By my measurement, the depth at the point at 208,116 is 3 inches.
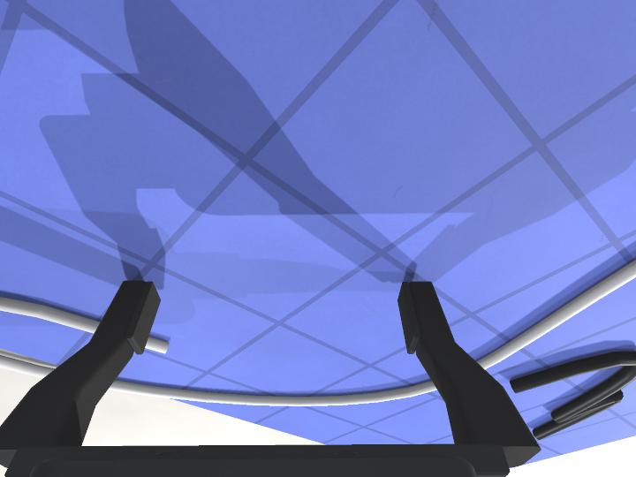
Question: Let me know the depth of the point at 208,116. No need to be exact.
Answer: 3 inches

